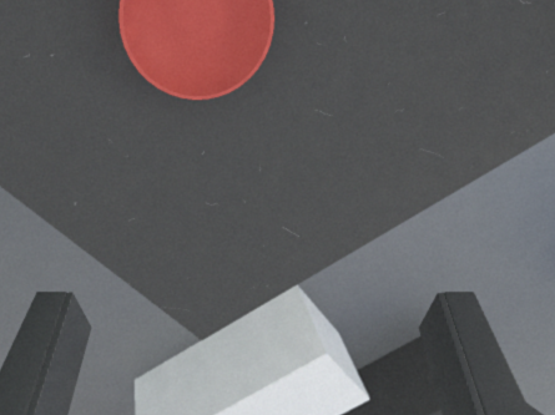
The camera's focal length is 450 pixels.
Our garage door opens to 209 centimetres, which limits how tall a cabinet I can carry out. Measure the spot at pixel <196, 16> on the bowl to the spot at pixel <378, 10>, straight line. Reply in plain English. roughly 16.9 centimetres
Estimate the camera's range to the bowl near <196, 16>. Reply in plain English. 38 centimetres or so.
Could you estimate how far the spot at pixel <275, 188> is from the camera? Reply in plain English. It's 51.4 centimetres away.
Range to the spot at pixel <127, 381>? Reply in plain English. Looks like 160.3 centimetres.
